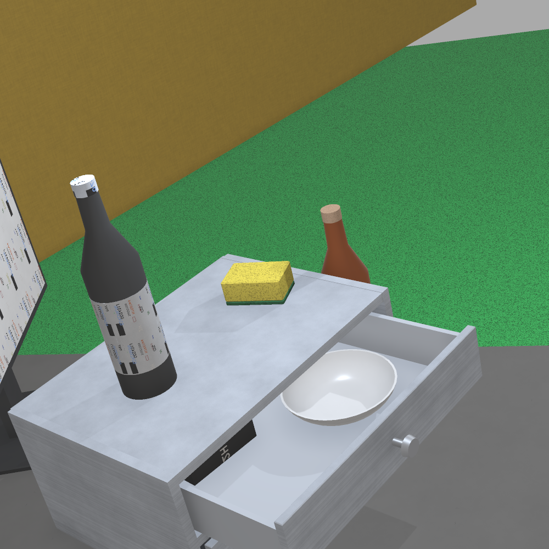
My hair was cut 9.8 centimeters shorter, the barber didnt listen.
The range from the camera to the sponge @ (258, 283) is 142.2 centimeters.
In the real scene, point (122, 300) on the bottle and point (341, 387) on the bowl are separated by 34.7 centimeters, point to point.
